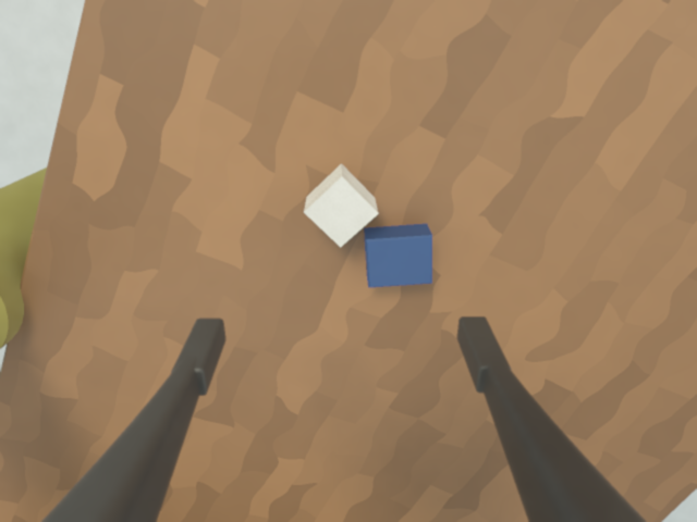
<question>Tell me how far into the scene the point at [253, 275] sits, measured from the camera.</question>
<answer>About 0.316 m from the camera.</answer>
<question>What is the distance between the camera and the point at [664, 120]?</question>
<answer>Roughly 0.28 m.</answer>
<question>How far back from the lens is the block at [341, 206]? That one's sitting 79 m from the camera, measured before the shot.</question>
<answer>It looks closer to 0.267 m, so I'd double-check that 79 m.</answer>
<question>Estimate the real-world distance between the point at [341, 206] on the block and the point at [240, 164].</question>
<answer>Somewhere around 0.067 m.</answer>
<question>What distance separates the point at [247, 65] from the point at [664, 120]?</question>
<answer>It's about 0.235 m.</answer>
